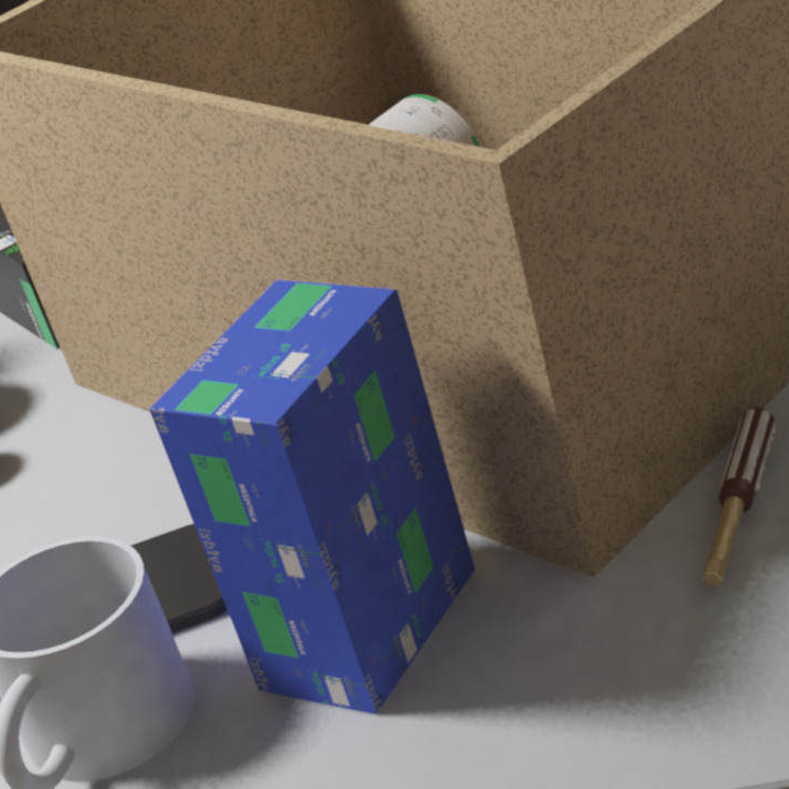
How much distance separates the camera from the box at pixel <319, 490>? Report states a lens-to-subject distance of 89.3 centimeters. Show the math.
Depth ~ 89.3 cm (given)
Answer: 89.3 cm
